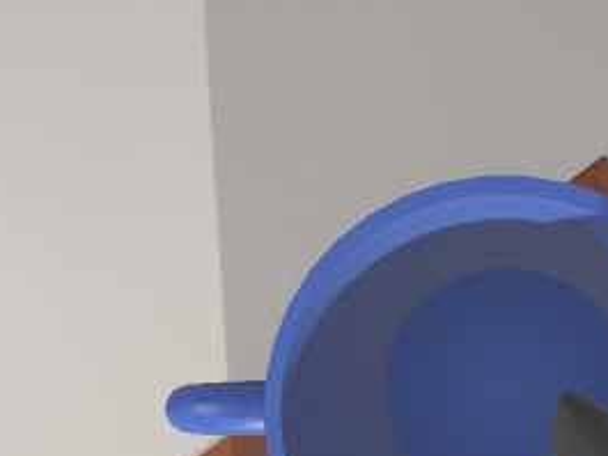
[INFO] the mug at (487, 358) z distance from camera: 9 in
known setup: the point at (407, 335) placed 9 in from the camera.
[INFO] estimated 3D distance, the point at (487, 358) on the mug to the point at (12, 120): 7 in
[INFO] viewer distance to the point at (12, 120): 11 in
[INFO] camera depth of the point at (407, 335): 9 in
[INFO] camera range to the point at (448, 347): 9 in
